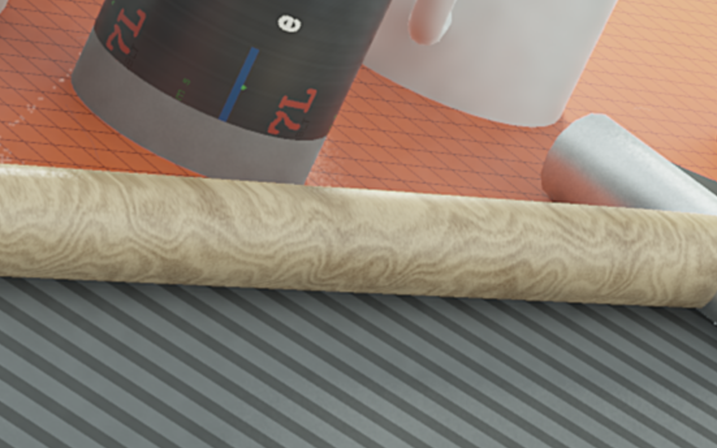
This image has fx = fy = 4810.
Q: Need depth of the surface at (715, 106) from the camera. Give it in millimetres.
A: 1457
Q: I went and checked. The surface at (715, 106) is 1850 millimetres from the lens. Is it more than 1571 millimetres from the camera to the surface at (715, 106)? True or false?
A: True.
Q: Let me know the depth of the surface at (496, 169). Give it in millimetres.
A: 1652
